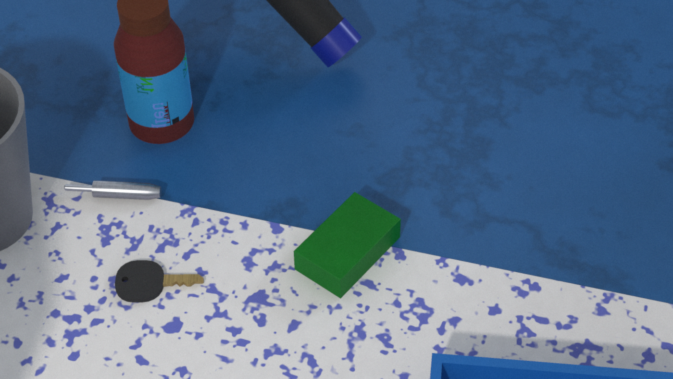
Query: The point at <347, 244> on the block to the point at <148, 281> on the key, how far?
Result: About 4.6 inches, straight-line.
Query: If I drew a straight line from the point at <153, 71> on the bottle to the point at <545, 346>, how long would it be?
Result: The distance is about 11 inches.
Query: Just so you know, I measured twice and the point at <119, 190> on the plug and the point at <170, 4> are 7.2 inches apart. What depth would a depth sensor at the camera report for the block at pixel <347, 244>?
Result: The depth is 28.8 inches.
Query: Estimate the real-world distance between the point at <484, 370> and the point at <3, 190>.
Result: 11.2 inches
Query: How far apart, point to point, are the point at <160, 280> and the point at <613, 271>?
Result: Straight line: 10.3 inches.
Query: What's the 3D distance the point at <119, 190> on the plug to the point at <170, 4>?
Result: Using the given value, 7.2 inches.
